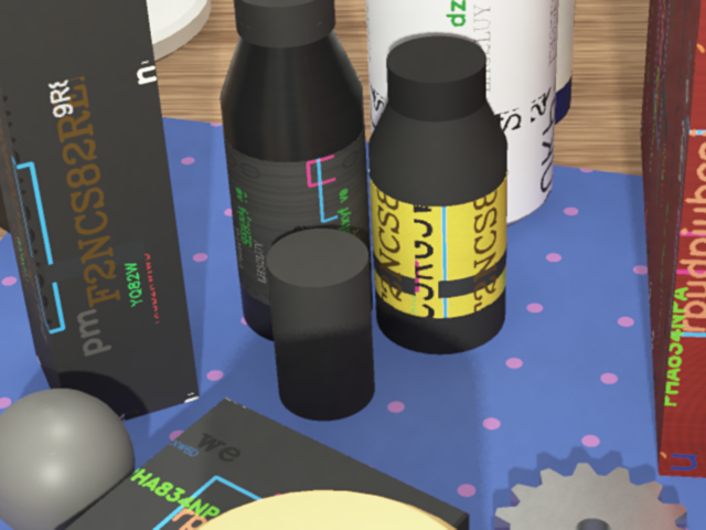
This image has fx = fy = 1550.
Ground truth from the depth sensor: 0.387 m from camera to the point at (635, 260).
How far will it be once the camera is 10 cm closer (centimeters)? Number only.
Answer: 28.7
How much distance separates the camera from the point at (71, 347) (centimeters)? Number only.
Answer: 32.8
